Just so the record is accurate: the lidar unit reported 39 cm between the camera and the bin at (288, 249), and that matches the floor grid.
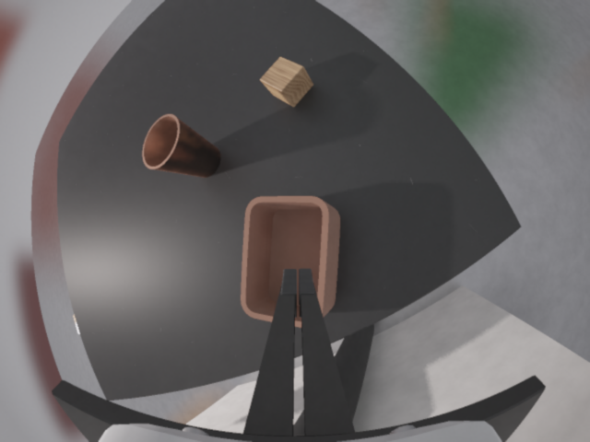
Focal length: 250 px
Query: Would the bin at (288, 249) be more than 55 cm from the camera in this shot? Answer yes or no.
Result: No
